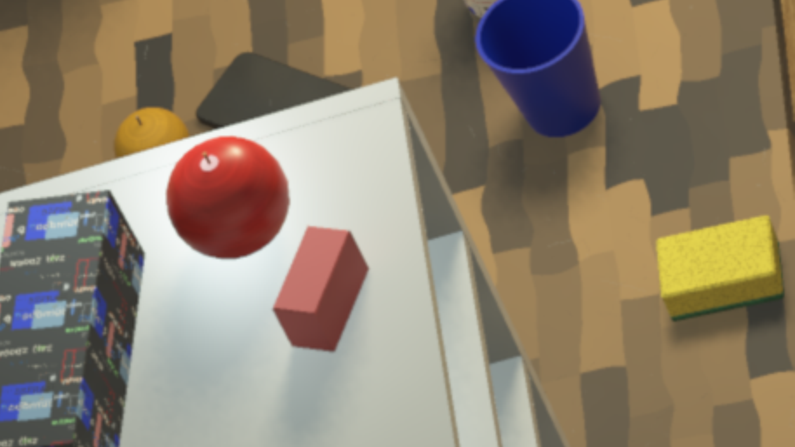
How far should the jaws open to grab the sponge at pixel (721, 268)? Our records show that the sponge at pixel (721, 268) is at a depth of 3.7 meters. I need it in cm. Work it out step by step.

Depth = 370.0 cm (from the question)
Opposite edges: (711, 228), (728, 308)
Size in the image = √((728 − 711)² + (308 − 228)²) = 82 px
Focal length ≈ 5040 px
Physical size = depth × size in the image ÷ focal length = 370.0 × 82 ÷ 5040 = 6.0 cm
